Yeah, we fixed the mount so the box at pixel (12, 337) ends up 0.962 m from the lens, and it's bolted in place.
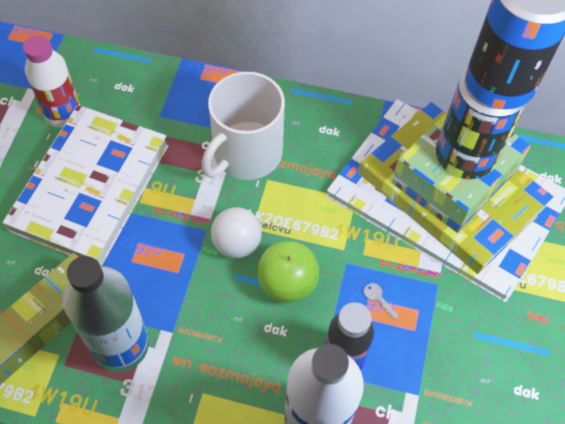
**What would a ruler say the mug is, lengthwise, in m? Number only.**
0.148

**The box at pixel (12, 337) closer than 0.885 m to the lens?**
no

